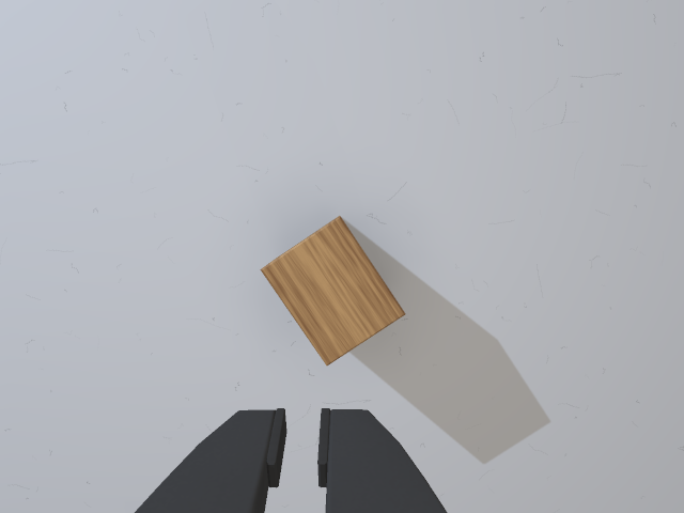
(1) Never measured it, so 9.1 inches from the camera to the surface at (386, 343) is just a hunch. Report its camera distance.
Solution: 8.8 inches
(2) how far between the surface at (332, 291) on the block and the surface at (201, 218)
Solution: 3.1 inches
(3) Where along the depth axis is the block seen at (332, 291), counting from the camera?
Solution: 6.8 inches
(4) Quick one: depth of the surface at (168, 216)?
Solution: 8.5 inches
